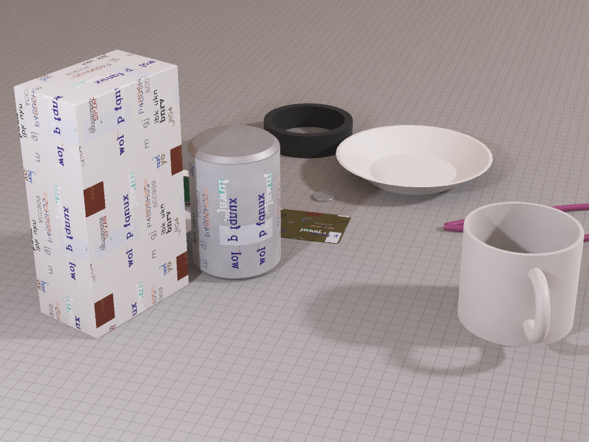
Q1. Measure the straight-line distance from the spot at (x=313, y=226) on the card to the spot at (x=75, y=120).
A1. Measured in 3D, the distance from the spot at (x=313, y=226) on the card to the spot at (x=75, y=120) is 30.3 centimeters.

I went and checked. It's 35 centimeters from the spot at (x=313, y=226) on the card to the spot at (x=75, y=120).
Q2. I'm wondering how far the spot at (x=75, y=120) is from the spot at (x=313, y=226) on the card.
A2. Measured in 3D, the distance from the spot at (x=313, y=226) on the card to the spot at (x=75, y=120) is 35 centimeters.

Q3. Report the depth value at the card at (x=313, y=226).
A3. The range from the camera to the card at (x=313, y=226) is 118.2 centimeters.

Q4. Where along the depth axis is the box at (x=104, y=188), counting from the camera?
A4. Seen from the camera, the box at (x=104, y=188) lies at a depth of 94.8 centimeters.

